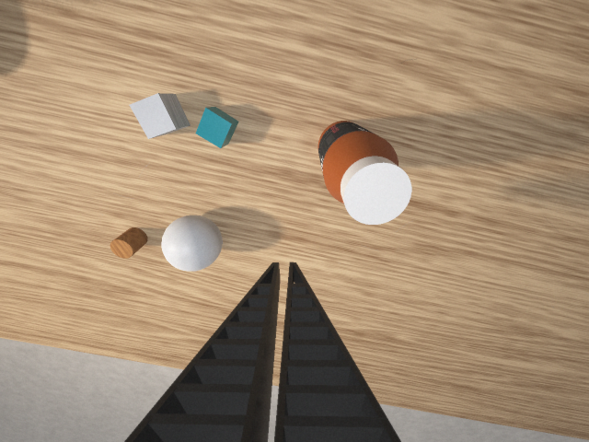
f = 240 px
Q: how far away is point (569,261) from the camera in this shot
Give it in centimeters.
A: About 26.2 cm.
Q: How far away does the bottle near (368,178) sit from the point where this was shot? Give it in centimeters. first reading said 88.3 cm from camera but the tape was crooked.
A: Roughly 10.4 cm from the viewpoint.
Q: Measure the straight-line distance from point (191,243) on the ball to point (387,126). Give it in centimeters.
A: They're about 20.4 cm apart.
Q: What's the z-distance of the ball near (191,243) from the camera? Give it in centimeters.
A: 21.4 cm, roughly.
